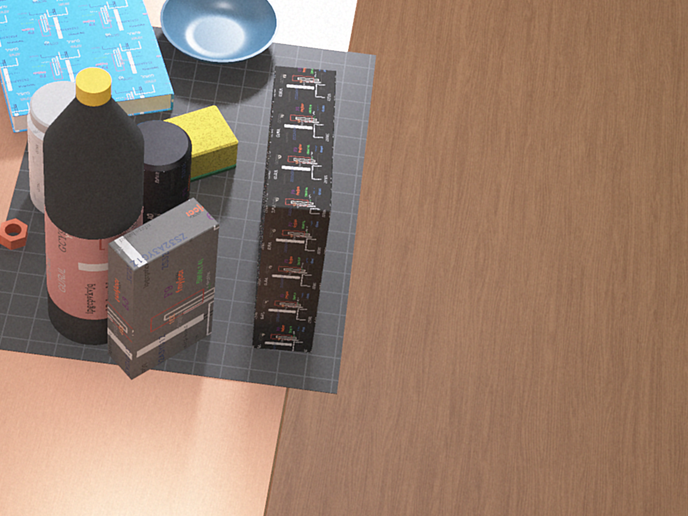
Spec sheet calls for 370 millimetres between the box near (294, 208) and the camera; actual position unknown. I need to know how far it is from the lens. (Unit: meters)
1.72 metres.
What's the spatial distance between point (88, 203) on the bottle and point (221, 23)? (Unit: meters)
0.5 metres.
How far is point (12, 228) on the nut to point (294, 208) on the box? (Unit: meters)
0.35 metres.
